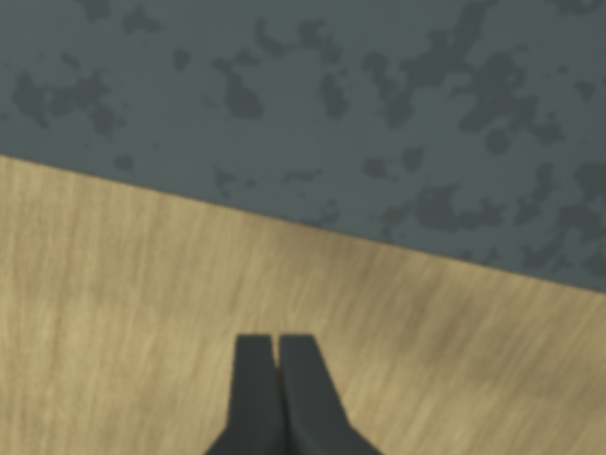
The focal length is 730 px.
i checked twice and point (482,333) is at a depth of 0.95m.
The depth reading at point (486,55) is 0.17m.
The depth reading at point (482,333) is 0.95m.
